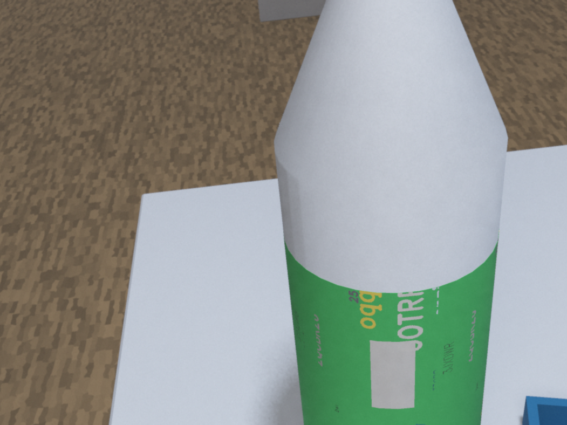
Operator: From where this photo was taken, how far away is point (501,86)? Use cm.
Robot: 273.5
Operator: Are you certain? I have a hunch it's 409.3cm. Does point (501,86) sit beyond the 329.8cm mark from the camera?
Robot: no
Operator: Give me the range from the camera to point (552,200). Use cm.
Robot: 52.7
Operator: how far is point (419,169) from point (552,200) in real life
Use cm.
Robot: 34.7
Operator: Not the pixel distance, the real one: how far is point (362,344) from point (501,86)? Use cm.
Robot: 265
